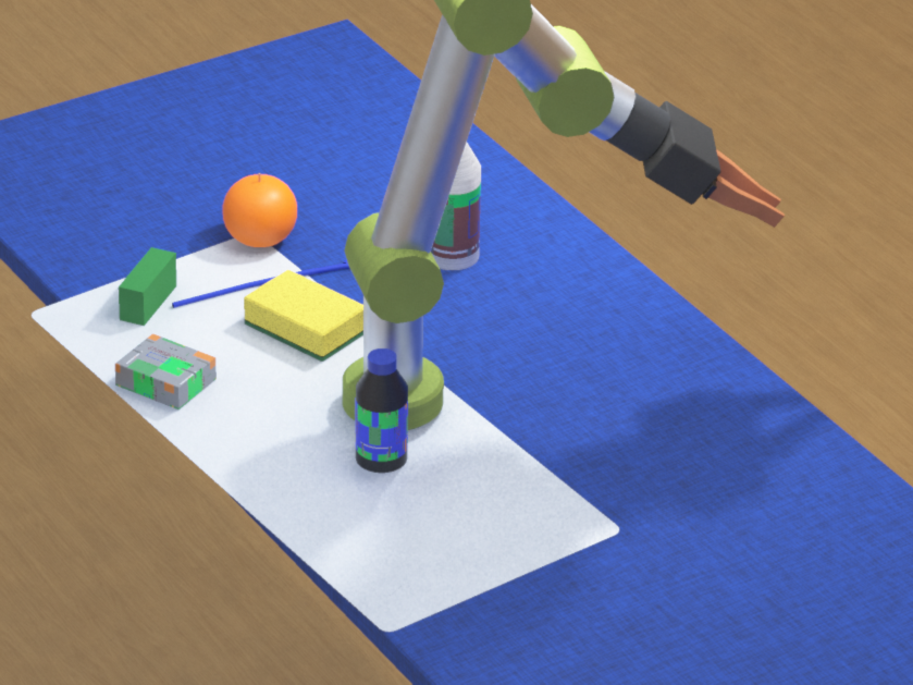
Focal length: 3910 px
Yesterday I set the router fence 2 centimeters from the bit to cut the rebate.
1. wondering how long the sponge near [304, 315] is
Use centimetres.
12 centimeters
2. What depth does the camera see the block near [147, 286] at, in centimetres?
423 centimeters
